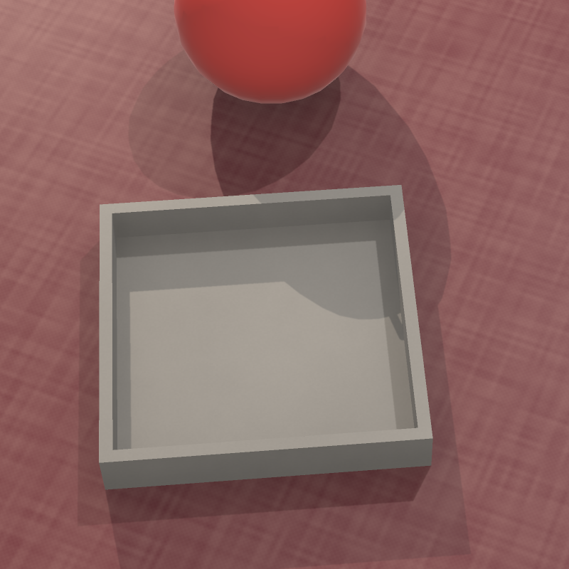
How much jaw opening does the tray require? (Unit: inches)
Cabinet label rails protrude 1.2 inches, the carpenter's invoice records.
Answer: 4 inches
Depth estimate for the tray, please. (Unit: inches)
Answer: 23.4 inches
